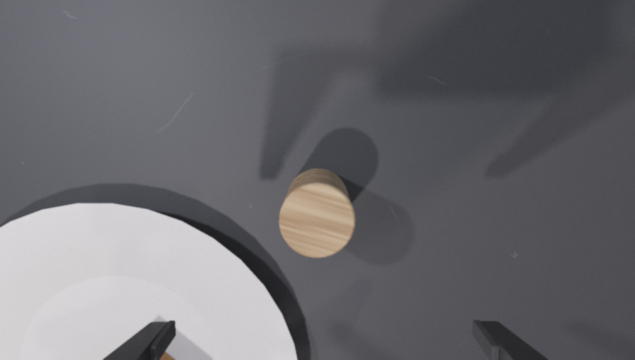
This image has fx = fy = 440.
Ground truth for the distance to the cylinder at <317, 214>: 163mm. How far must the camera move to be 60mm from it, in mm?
That comes to 103mm.

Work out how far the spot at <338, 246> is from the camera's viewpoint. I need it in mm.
That's 165mm.

